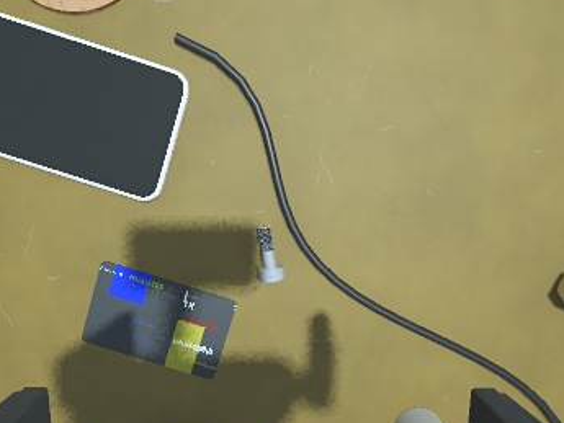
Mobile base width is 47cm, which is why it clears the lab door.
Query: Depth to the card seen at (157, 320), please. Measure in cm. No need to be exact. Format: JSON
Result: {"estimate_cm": 25}
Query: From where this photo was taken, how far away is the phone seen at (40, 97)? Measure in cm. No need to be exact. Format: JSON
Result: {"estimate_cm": 23}
